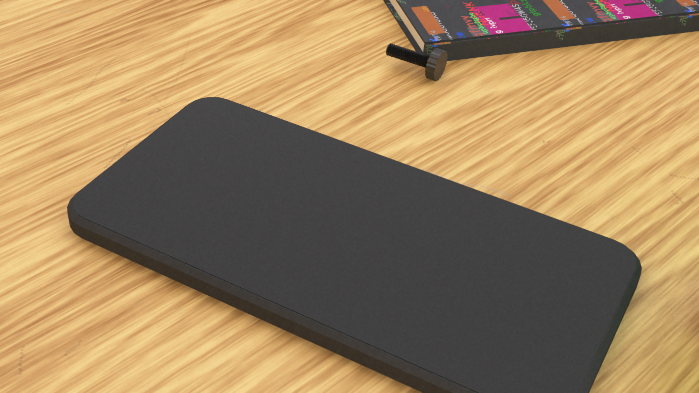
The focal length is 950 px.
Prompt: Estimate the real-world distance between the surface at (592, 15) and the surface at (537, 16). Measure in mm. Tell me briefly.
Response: Somewhere around 23 millimeters.

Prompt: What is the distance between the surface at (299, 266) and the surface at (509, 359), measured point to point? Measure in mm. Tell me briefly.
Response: My estimate is 64 millimeters.

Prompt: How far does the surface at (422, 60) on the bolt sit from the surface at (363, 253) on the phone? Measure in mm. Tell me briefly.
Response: Around 111 millimeters, point to point.

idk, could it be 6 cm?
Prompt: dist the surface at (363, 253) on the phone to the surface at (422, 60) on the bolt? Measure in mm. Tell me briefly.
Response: That's roughly 111 millimeters.

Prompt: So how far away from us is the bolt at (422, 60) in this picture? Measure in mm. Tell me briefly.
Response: 359 millimeters.

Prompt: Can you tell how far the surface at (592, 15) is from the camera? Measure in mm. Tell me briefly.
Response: Depth: 388 millimeters.

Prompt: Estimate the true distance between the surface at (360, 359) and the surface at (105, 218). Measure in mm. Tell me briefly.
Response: It's about 89 millimeters.

